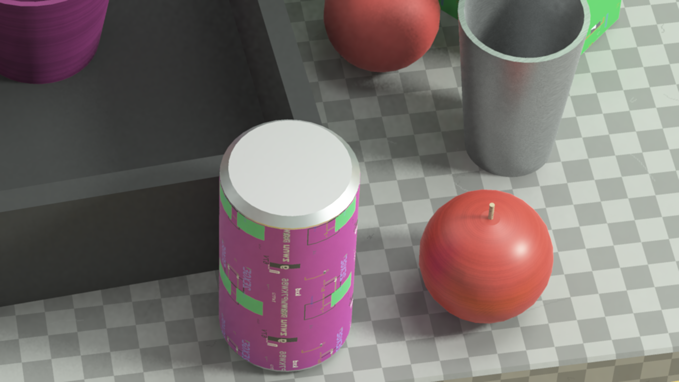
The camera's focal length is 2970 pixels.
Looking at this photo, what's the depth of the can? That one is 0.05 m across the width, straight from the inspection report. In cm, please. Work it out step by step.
True size ≈ 5.0 cm (given)
Opposite edges: (219, 243), (355, 248)
Size in pixels = √((355 - 219)² + (248 - 243)²) = 136 px
Distance = focal length × true size / size in pixels = 2970 × 5.0 / 136 = 109.2 cm
